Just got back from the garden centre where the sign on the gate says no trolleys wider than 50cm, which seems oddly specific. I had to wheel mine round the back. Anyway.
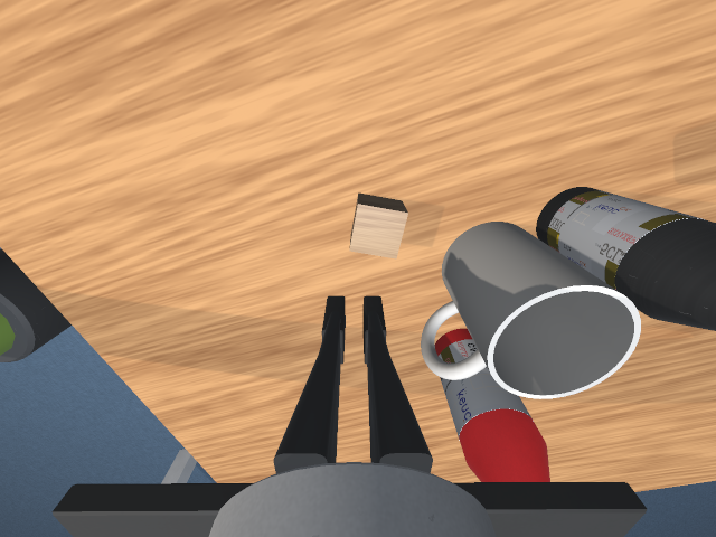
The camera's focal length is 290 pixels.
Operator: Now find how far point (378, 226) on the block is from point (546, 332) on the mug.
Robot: approx. 13.3cm
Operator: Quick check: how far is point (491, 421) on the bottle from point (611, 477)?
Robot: approx. 33cm
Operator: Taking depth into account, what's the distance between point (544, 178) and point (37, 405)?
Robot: approx. 239.5cm
